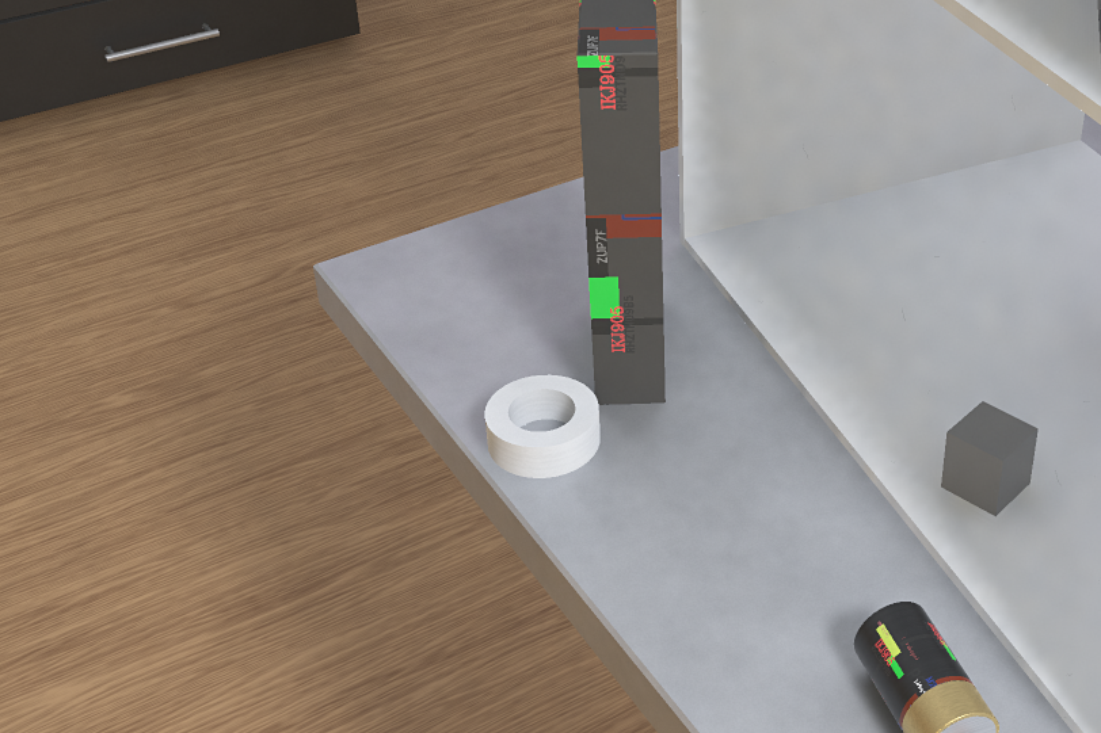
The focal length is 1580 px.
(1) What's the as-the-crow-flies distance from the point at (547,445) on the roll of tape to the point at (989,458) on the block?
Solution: Around 20.3 cm
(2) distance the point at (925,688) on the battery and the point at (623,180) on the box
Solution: Around 26.1 cm
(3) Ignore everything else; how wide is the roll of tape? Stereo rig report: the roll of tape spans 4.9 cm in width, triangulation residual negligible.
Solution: 4.9 cm
